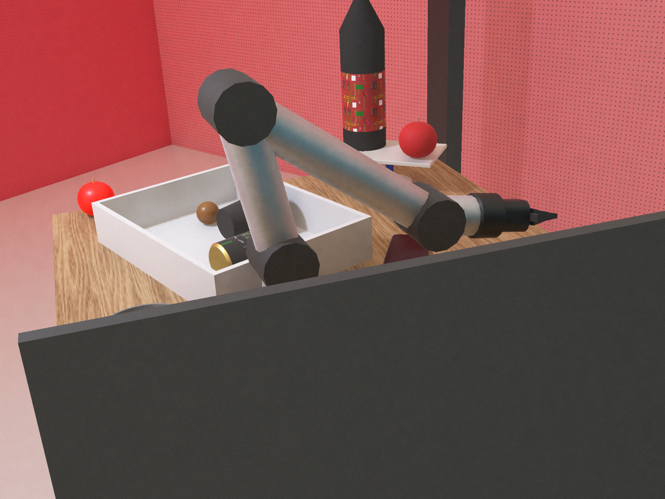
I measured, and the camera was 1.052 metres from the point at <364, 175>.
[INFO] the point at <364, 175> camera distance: 1.052 metres
